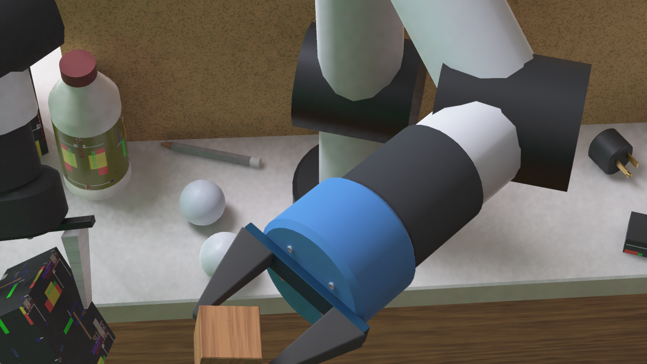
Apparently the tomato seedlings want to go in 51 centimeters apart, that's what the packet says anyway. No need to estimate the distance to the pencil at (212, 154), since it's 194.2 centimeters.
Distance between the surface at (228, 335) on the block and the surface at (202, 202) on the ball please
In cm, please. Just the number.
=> 63.8
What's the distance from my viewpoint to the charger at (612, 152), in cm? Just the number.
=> 190.3
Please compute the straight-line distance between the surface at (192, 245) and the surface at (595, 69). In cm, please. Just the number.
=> 50.8
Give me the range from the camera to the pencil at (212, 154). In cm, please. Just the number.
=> 194.2
